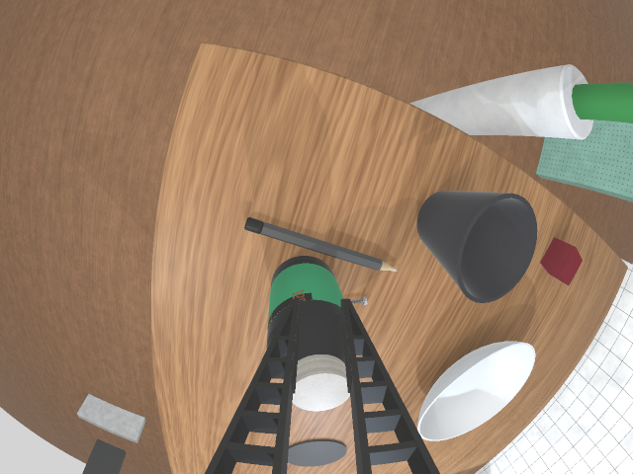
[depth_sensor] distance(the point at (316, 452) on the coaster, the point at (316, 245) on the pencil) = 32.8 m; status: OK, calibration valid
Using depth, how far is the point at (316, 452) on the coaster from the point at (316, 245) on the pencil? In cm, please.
Roughly 32.8 centimeters. The 32.8 m figure must have the wrong number or unit.

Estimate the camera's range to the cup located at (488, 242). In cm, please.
About 18.8 centimeters

